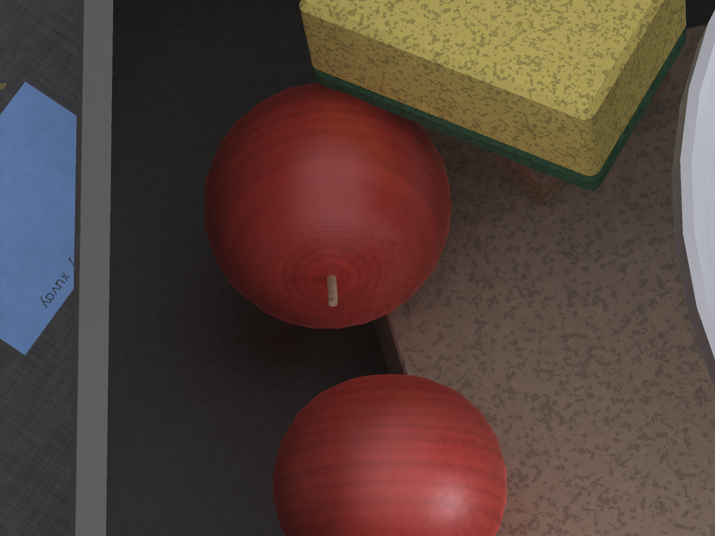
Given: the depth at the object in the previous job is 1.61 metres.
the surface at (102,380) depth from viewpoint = 0.63 metres
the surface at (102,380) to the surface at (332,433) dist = 0.11 metres
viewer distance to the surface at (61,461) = 0.85 metres
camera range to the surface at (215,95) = 0.88 metres
